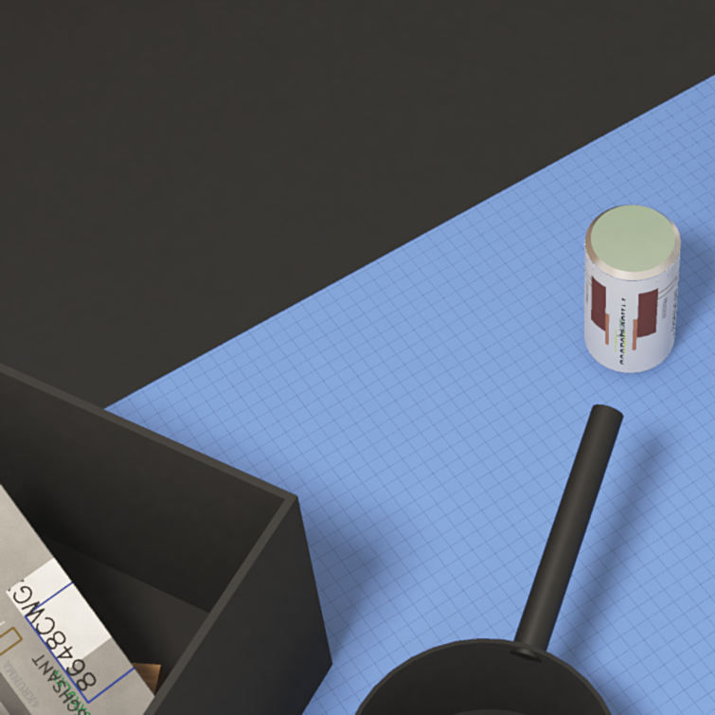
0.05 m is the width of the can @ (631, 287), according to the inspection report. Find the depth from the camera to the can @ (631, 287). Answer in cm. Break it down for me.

Actual size = 5.0 cm, as given
Edges: (584, 288), (677, 288)
Size in pixels = 677 - 584 = 93 px
Focal length ≈ 2130 px
Depth = focal length · actual size / size in pixels = 2130 · 5.0 / 93 = 114.5 cm
